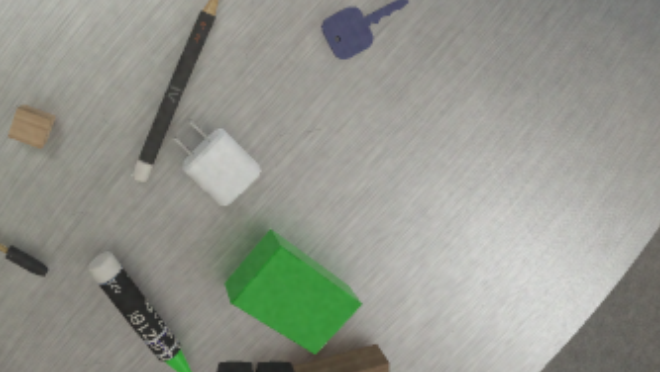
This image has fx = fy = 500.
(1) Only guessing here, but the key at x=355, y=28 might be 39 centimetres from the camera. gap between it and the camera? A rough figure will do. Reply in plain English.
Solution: The depth of the key at x=355, y=28 is 29 centimetres.
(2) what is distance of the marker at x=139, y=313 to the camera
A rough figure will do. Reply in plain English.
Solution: The range from the camera to the marker at x=139, y=313 is 28 centimetres.
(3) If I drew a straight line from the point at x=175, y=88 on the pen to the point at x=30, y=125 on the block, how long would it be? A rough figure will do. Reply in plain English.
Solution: A string stretched from the point at x=175, y=88 on the pen to the point at x=30, y=125 on the block would measure 8 centimetres.
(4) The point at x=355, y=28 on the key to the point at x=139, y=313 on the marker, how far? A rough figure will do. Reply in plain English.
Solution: The Euclidean distance from the point at x=355, y=28 on the key to the point at x=139, y=313 on the marker measures 22 centimetres.
